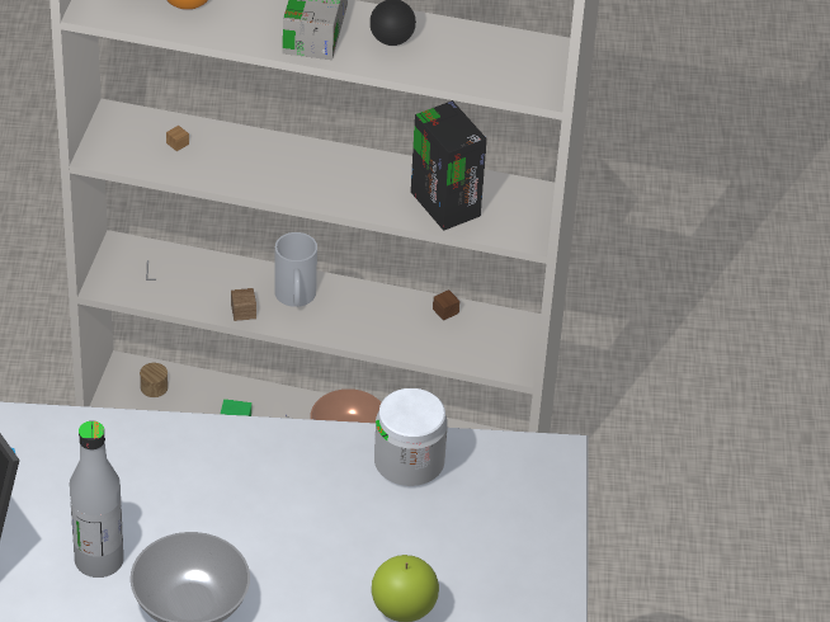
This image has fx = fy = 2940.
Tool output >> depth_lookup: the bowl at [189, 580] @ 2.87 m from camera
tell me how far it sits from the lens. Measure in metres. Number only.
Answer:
2.87
